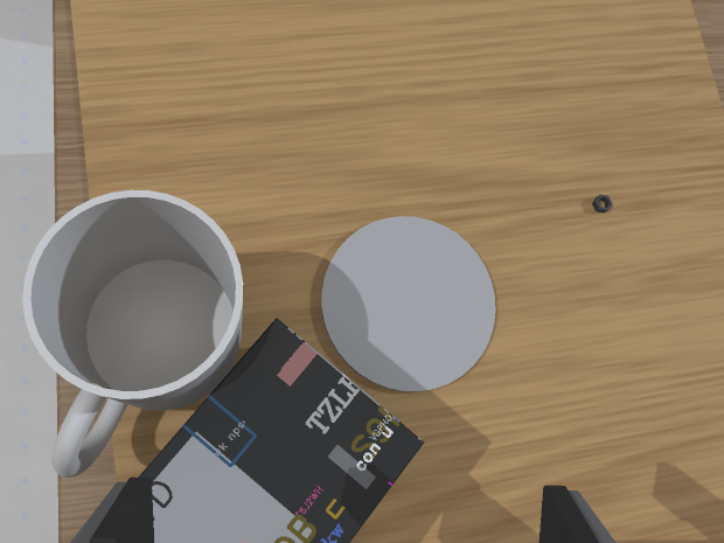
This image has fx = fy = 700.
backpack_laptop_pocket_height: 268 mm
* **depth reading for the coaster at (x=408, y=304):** 397 mm
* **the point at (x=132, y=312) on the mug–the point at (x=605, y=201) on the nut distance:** 287 mm
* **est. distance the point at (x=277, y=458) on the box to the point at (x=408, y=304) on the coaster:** 139 mm
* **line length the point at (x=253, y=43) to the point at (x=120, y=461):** 251 mm
